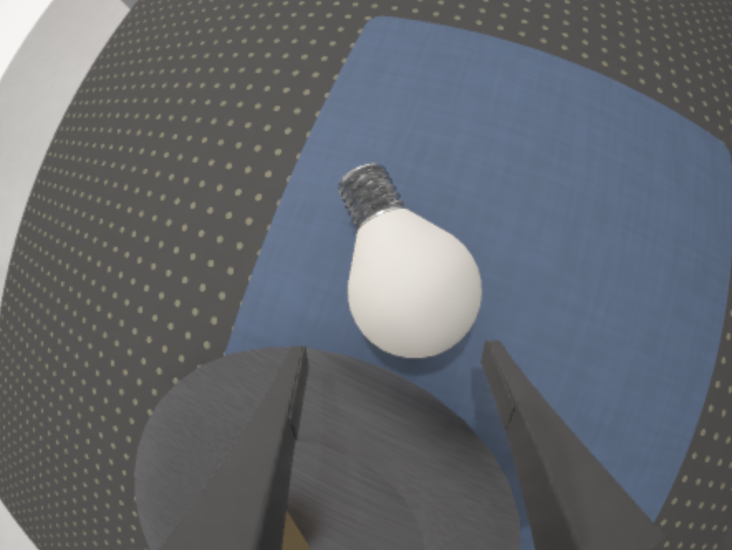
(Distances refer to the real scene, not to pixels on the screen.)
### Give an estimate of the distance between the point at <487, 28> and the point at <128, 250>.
304 mm

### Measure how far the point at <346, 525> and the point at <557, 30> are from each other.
356 mm

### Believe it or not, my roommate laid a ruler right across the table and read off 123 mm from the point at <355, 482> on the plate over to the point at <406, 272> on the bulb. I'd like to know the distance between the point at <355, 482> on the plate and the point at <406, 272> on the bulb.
123 mm

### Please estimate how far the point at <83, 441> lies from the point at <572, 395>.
363 mm

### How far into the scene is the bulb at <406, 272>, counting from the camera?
131 mm

